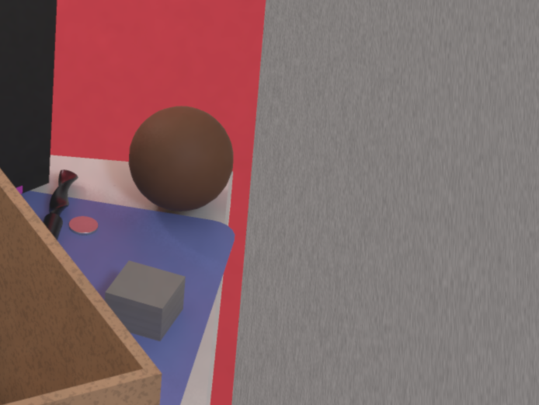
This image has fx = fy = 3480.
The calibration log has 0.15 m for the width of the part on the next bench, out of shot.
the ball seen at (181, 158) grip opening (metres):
0.07
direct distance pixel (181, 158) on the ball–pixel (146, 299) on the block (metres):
0.12
